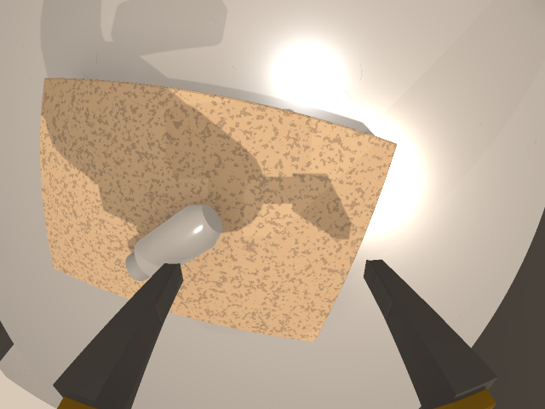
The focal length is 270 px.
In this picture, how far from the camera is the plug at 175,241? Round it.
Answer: 11 cm
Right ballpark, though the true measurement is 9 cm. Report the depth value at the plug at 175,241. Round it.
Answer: 9 cm
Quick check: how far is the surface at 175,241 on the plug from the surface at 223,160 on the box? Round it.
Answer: 3 cm
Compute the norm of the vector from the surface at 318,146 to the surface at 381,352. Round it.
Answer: 17 cm
